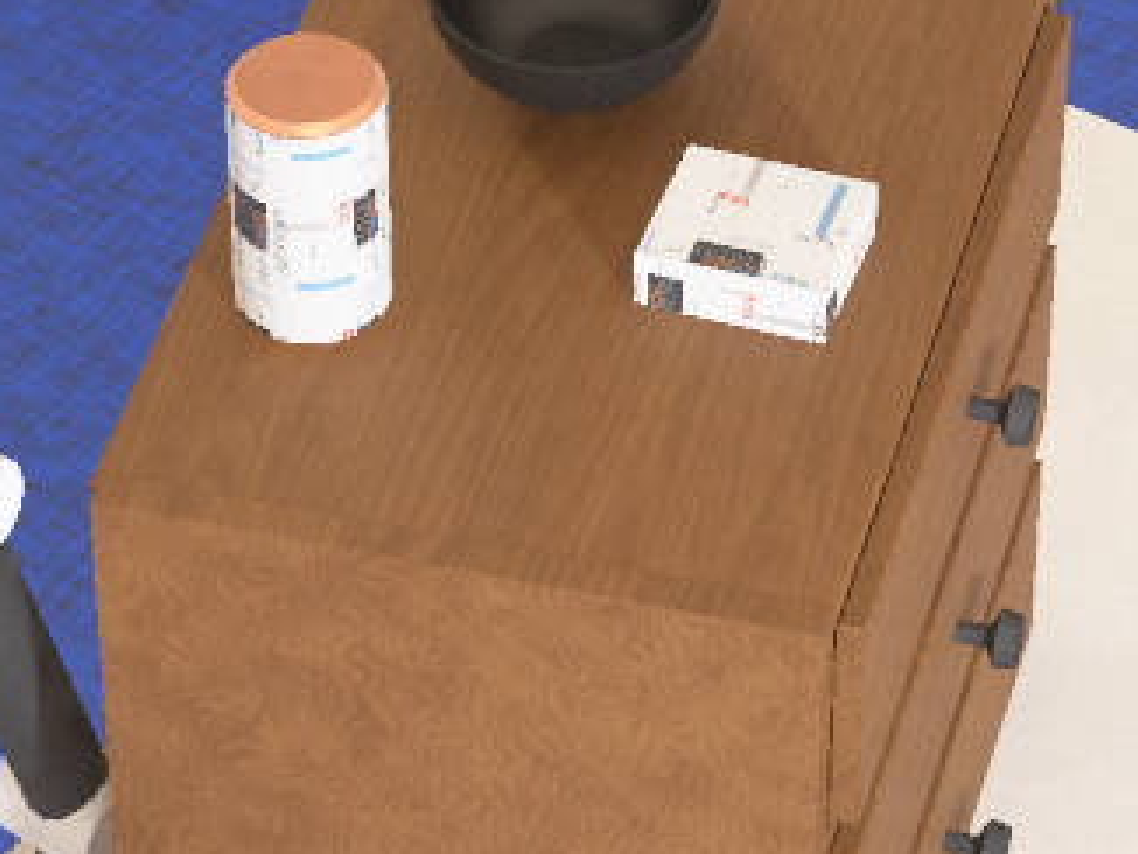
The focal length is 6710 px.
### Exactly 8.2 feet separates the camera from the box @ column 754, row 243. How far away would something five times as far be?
41 feet.

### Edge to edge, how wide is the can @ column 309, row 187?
~0.2 feet.

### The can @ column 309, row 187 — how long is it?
~0.4 feet.

